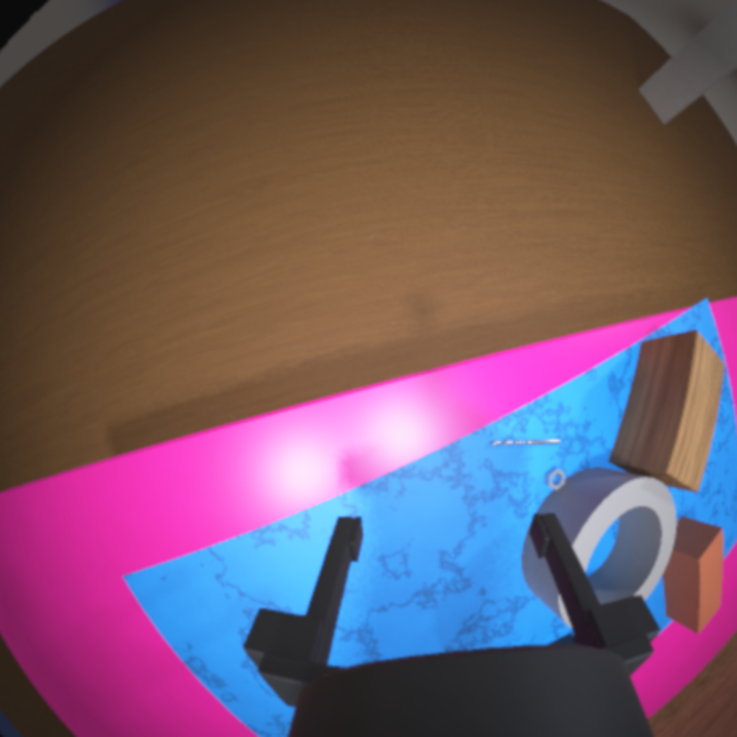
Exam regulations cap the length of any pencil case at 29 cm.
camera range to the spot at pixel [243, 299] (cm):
85
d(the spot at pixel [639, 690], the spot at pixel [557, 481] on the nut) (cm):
39
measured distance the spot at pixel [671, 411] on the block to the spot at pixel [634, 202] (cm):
148
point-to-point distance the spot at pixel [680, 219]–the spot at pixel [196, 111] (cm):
224
